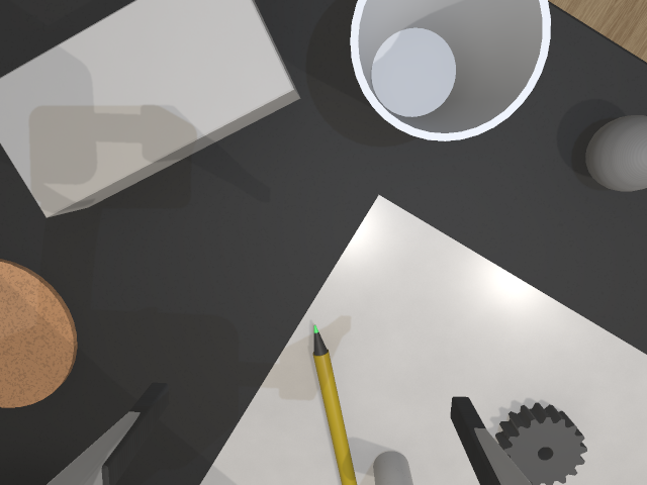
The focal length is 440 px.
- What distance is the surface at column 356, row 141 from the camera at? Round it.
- Roughly 25 centimeters.
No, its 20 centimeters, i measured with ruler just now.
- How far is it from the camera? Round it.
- According to the information above, 20 centimeters.
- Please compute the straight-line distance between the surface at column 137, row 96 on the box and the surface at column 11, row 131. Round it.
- It comes to 5 centimeters.
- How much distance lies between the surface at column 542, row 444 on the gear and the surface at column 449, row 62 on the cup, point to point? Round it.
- It comes to 19 centimeters.
